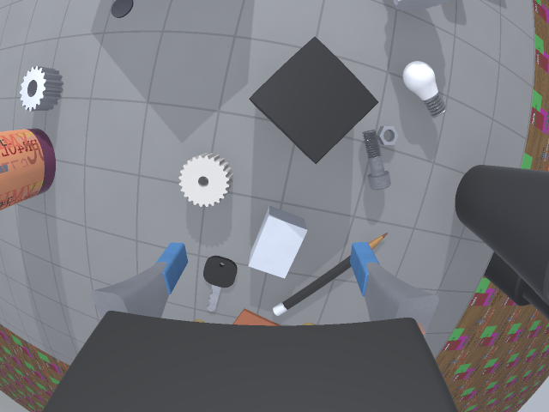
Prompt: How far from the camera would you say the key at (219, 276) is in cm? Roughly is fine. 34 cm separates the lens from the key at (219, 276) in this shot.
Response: 34 cm

